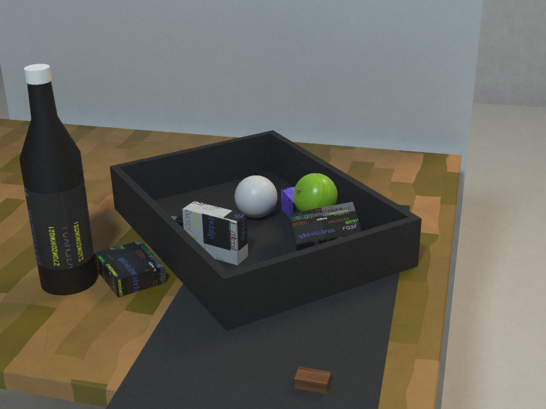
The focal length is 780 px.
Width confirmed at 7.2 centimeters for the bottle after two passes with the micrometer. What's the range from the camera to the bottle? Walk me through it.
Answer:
True size ≈ 7.2 cm (your figure)
Edge pixels: (24, 183), (83, 175)
Apparent size = √((83 − 24)² + (183 − 175)²) = 60 px
Distance = focal length × true size ÷ apparent size = 780 × 7.2 ÷ 60 = 93.6 cm
